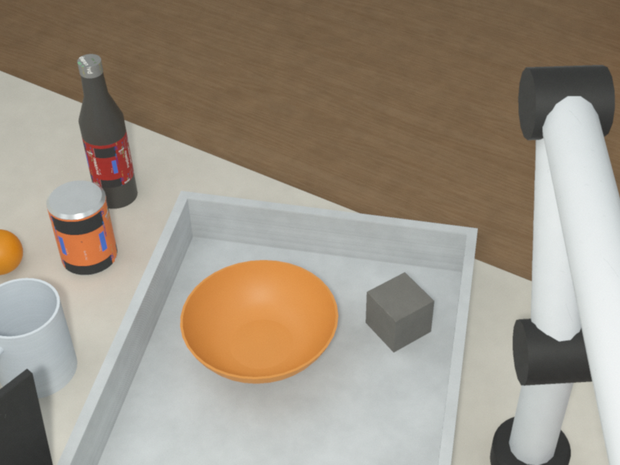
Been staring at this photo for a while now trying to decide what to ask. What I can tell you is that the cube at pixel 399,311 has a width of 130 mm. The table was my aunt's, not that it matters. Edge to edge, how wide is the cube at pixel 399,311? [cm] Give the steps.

Actual size ~ 13.0 cm (from the question)
So the width is 13.0 cm.
